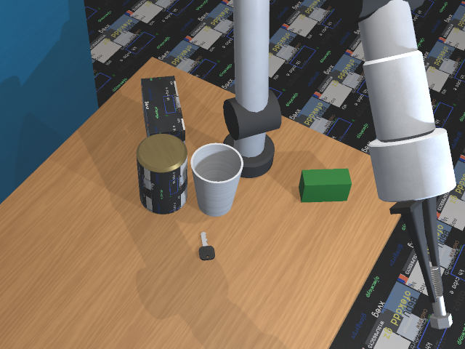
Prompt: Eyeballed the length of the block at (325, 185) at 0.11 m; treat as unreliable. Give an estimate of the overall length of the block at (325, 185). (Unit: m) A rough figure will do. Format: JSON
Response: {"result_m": 0.08}

